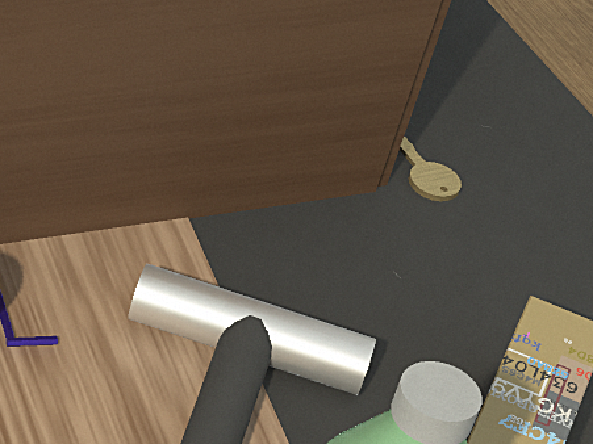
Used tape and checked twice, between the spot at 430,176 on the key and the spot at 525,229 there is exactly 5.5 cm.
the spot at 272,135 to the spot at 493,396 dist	18.3 cm
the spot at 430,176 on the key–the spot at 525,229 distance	5.5 cm
